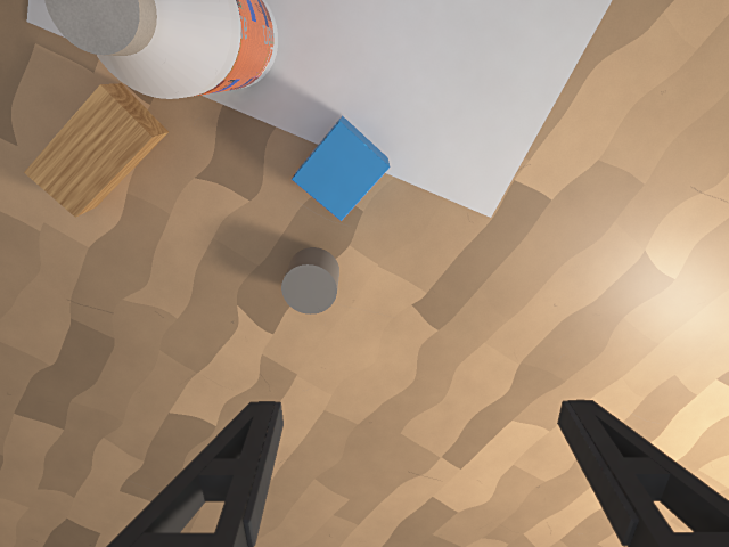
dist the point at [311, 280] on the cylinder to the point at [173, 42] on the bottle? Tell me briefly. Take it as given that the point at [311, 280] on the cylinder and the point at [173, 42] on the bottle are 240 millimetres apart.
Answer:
Based on your figure, 240 millimetres.
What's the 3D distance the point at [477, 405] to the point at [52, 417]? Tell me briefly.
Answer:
Straight line: 527 millimetres.
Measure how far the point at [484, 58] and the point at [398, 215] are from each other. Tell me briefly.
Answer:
I get 157 millimetres.
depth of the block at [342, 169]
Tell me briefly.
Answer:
The depth is 377 millimetres.
